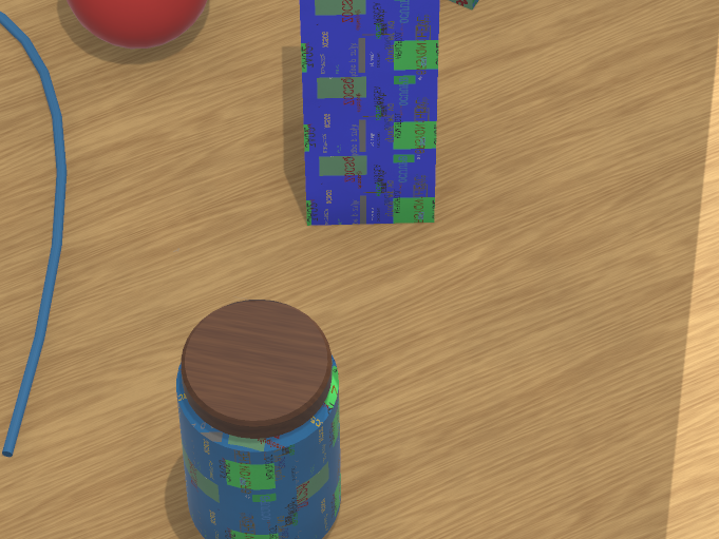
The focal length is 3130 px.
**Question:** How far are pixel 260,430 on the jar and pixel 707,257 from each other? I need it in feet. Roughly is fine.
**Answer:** About 1 foot

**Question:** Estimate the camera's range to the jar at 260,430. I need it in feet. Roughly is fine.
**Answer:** About 5 feet

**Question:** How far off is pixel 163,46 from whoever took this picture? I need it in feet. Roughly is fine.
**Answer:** About 6 feet

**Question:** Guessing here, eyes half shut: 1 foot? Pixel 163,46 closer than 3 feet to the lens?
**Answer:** No

